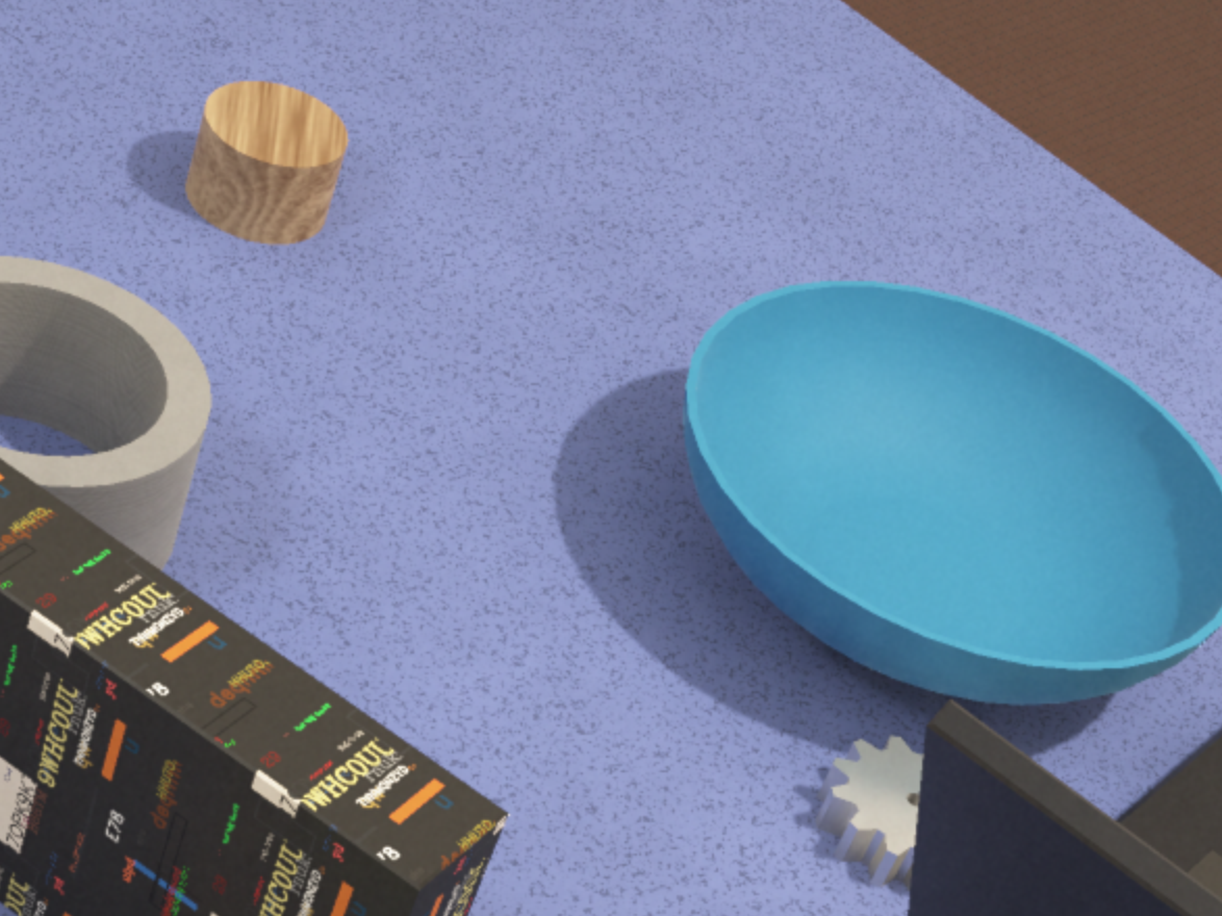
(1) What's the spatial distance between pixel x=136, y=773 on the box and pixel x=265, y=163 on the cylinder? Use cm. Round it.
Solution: 33 centimetres
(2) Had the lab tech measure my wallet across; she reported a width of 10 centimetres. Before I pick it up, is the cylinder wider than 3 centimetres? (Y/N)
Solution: Y
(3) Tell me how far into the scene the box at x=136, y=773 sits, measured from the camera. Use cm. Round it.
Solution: 73 centimetres
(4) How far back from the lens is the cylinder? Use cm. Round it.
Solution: 100 centimetres
